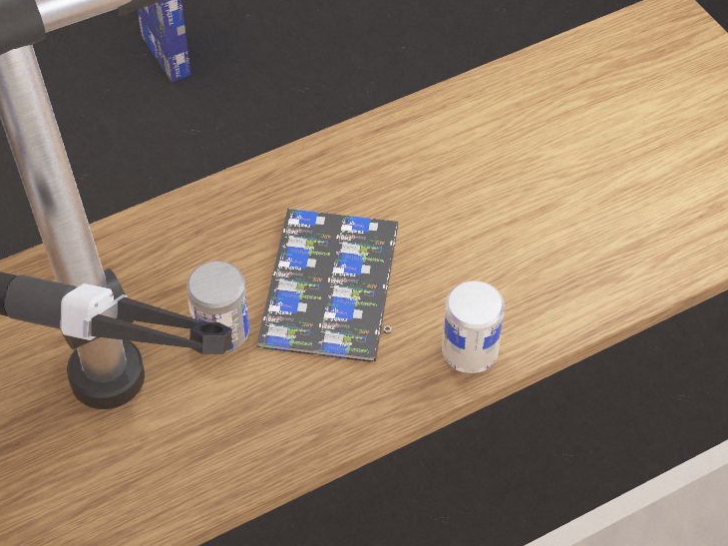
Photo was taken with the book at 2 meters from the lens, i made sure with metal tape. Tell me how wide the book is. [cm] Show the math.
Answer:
Distance from the camera = 200.0 cm (given)
Endpoints: (272, 275), (386, 294)
Size in pixels = √((386 − 272)² + (294 − 275)²) = 116 px
Focal length ≈ 1480 px
Actual size = distance from the camera × size in pixels / focal length = 200.0 × 116 / 1480 = 15.7 cm
